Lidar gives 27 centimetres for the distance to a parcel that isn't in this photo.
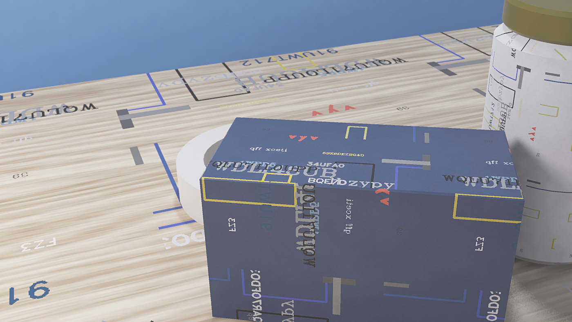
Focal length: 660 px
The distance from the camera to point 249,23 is 73.5 centimetres.
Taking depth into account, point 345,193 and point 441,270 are 5.4 centimetres apart.
